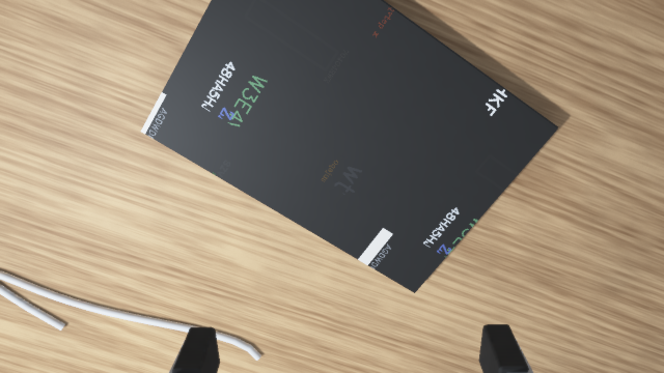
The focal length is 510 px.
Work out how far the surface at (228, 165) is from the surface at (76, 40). 0.131 m
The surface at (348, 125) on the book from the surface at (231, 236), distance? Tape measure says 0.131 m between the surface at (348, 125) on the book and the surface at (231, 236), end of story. 0.131 m
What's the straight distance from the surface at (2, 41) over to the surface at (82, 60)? 0.053 m
